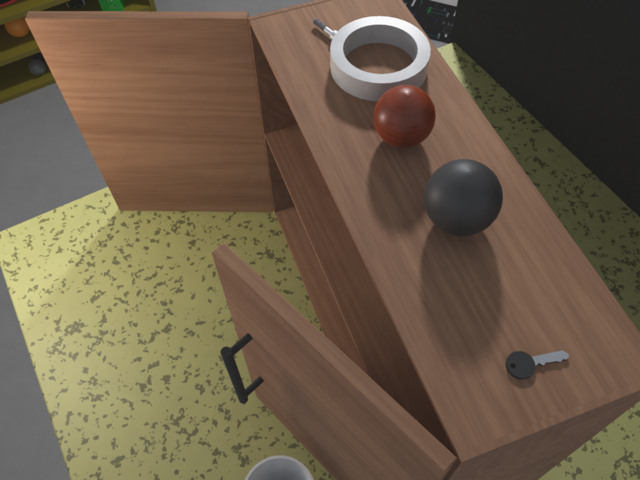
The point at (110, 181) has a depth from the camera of 945 millimeters.
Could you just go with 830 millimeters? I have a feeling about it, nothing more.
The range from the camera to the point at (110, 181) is 945 millimeters.
